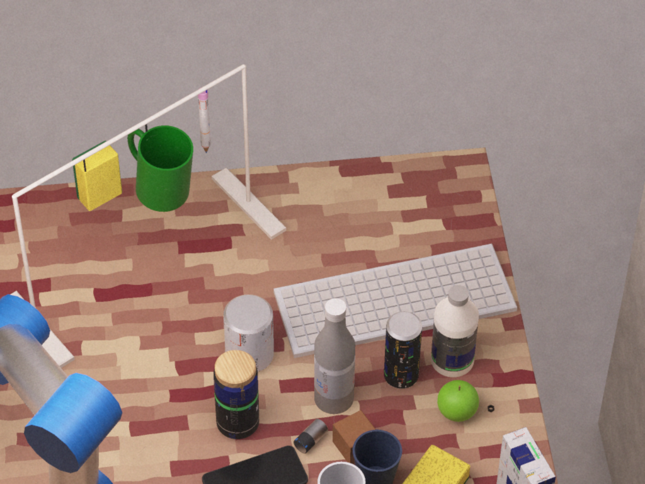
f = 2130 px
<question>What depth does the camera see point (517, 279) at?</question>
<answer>14.7 ft.</answer>
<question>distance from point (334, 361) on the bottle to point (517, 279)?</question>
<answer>4.8 ft.</answer>
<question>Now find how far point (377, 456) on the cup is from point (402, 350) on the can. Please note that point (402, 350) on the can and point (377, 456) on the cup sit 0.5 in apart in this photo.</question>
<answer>0.5 in can't be right. It looks like about 0.5 ft.</answer>
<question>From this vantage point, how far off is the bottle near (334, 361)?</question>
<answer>10.2 ft.</answer>
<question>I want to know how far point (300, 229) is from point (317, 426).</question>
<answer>1.3 ft.</answer>
